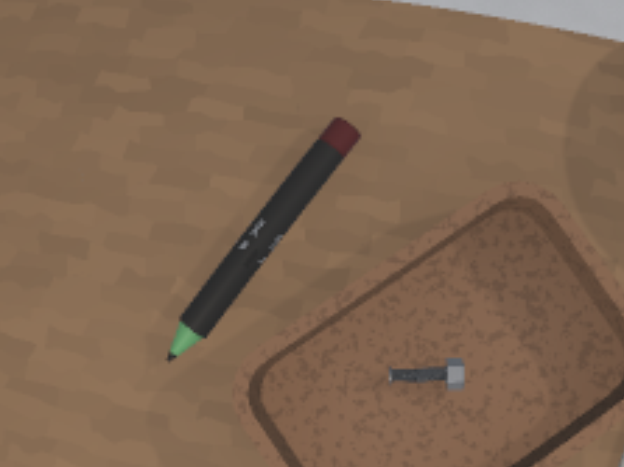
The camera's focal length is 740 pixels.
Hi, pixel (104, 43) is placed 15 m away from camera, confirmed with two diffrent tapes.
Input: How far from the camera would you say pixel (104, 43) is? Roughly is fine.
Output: It looks closer to 15 in, so I'd double-check that 15 m.
